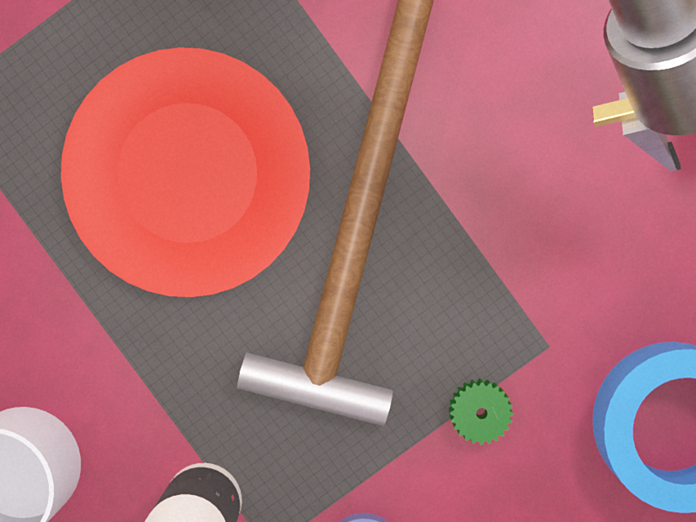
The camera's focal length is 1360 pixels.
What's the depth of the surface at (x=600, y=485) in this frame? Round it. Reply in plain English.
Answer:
About 101 centimetres from the camera.
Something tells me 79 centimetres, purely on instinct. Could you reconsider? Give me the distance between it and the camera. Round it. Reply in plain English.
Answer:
Somewhere near 101 centimetres.
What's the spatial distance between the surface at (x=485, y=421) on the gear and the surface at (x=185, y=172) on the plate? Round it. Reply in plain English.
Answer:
Somewhere around 28 centimetres.
